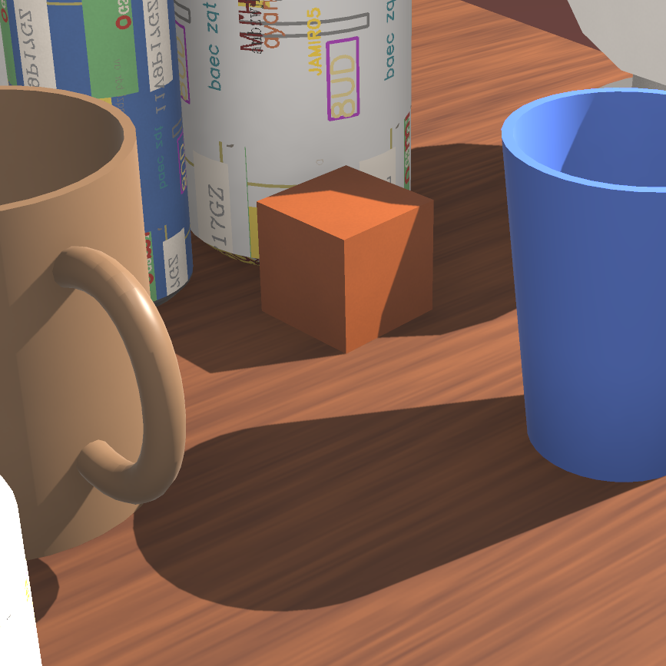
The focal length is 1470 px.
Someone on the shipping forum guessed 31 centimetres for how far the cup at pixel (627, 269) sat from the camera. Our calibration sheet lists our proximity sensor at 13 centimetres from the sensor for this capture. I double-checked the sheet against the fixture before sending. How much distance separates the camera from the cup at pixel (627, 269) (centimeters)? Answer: 36 centimetres
